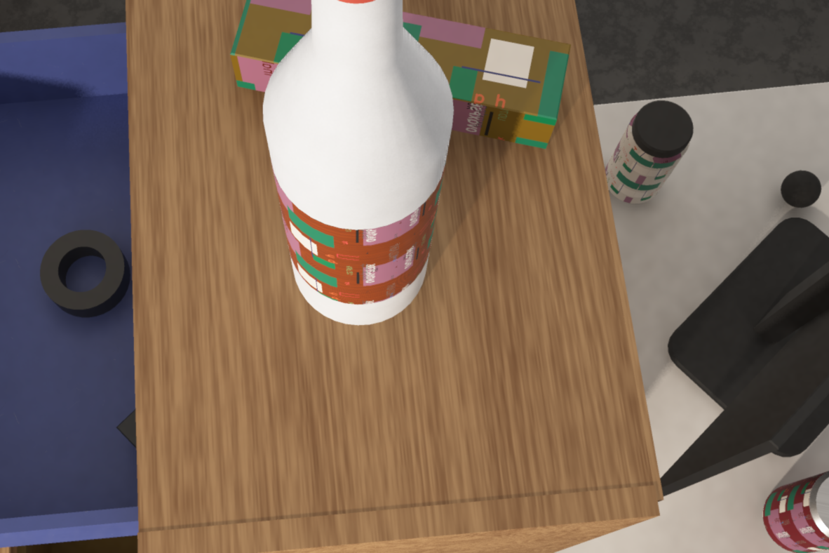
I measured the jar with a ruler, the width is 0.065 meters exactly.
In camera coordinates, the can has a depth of 0.998 meters.
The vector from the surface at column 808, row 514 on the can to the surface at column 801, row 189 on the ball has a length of 0.384 meters.
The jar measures 0.065 meters across.
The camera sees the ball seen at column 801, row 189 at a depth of 1.189 meters.
